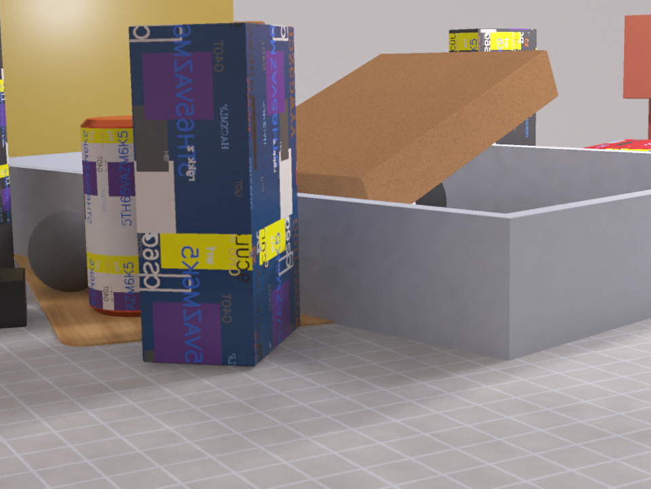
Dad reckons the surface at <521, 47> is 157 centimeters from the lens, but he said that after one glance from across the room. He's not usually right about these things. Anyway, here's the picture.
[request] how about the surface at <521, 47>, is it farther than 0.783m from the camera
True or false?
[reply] True
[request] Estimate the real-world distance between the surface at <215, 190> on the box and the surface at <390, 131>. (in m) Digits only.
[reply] 0.246
